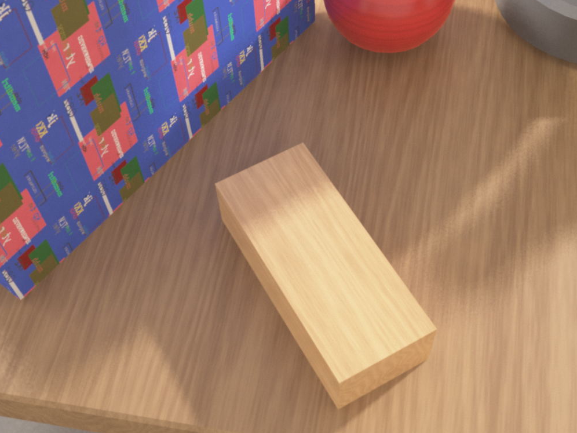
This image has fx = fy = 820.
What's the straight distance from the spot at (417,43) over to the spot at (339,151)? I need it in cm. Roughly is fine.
7 cm.
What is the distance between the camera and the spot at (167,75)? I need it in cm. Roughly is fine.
36 cm.
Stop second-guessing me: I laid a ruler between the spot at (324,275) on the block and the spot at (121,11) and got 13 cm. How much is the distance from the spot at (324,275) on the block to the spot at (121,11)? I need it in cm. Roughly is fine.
13 cm.
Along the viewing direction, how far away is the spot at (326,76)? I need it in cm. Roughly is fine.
43 cm.
